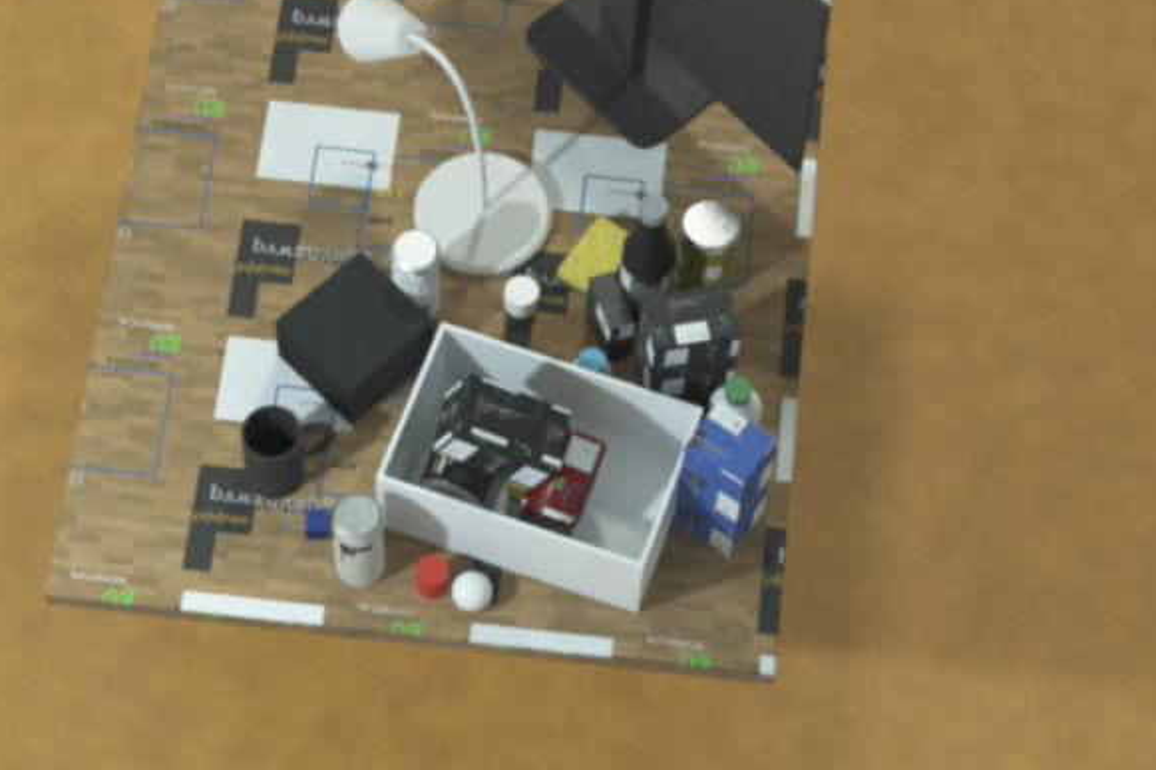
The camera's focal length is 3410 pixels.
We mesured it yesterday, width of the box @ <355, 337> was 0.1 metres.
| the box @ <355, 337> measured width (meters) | 0.1 |
